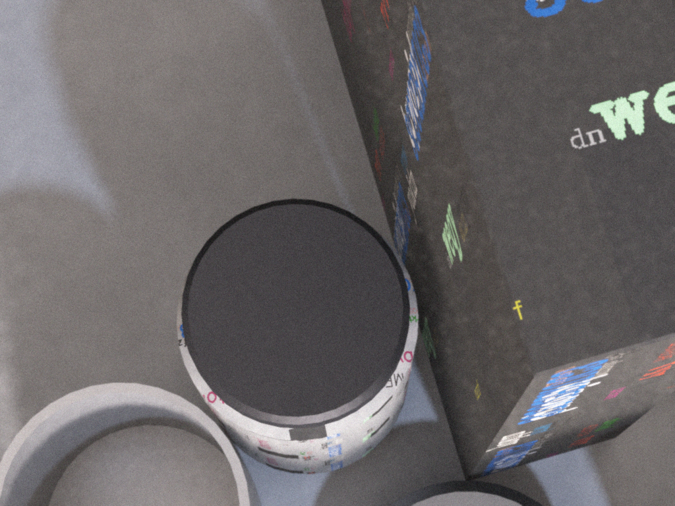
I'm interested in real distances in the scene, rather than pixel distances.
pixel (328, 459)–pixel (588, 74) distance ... 258 mm
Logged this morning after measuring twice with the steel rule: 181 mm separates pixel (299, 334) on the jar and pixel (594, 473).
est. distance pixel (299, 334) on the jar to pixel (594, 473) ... 181 mm
